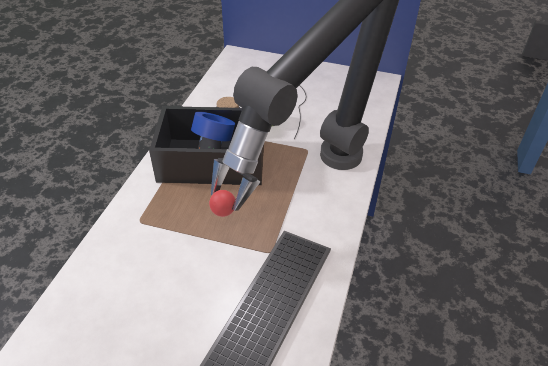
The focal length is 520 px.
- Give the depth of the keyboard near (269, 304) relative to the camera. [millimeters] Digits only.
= 1169
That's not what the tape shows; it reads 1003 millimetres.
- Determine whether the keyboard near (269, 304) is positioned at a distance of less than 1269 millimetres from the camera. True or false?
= True.
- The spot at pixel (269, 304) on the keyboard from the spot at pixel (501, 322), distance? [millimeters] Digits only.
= 1090
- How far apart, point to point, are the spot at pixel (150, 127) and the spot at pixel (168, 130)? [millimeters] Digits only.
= 1187
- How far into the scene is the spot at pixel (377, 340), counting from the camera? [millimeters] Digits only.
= 1684
